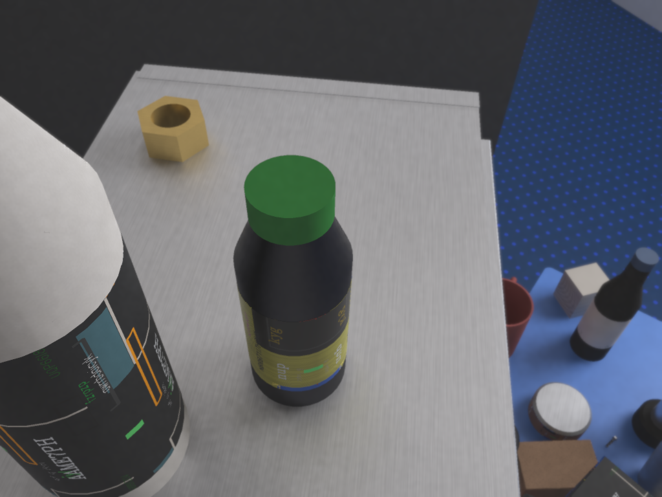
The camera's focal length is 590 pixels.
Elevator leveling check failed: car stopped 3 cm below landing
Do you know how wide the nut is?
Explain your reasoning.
Distance ≈ 36.4 cm
Endpoints: (143, 137), (204, 120)
Span in the image = √((204 − 143)² + (137 − 120)²) = 63 px
Real span = distance × span in the image / focal length = 36.4 × 63 / 590 = 3.9 cm
